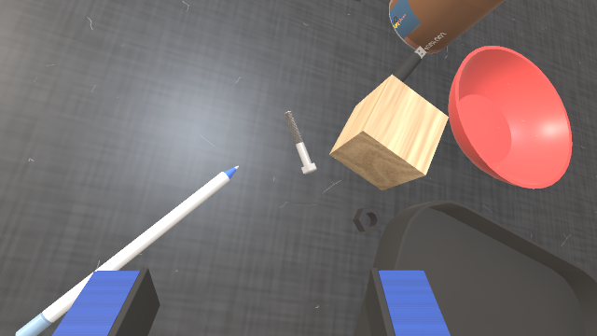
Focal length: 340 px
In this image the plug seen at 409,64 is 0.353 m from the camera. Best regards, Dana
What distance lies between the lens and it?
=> 0.353 m
